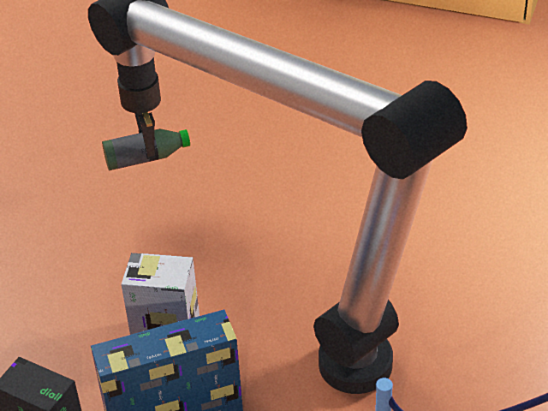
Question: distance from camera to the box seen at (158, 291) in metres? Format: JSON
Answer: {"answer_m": 1.83}

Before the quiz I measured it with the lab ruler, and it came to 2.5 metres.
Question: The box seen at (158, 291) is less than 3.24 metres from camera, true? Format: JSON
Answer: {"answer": true}

